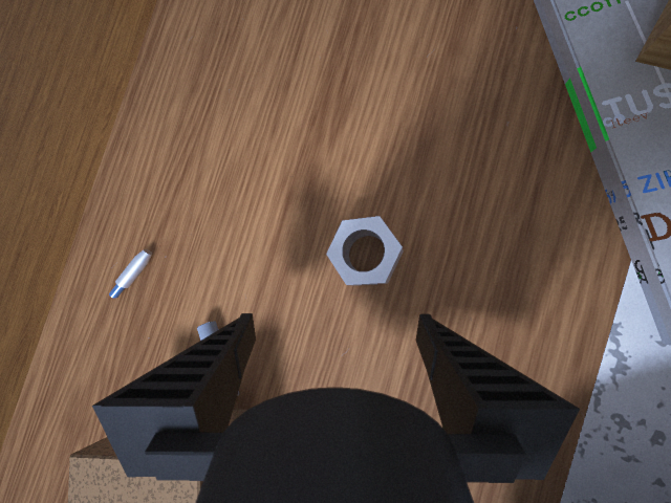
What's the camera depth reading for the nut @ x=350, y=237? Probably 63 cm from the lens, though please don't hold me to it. 15 cm
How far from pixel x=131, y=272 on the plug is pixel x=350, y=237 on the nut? 15 cm
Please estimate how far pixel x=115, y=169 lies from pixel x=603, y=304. 30 cm
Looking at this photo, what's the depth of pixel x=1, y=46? 151 cm
